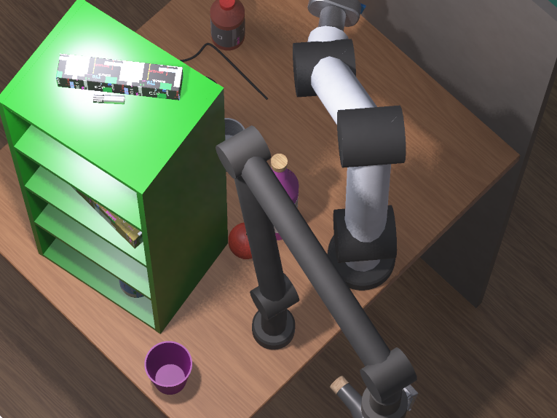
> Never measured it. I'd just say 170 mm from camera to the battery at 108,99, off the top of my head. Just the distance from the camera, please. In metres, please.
Roughly 3.21 m.
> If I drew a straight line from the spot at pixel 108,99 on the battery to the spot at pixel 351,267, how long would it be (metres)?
Roughly 0.8 m.
